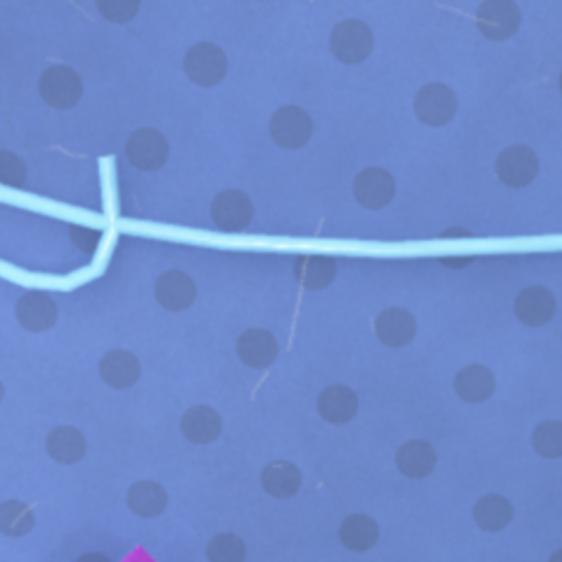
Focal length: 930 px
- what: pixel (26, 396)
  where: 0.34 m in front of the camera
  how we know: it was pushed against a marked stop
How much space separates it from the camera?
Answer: 0.34 m
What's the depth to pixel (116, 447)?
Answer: 0.34 m
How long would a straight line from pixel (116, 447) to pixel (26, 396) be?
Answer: 0.036 m
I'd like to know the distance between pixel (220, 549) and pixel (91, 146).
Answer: 0.15 m
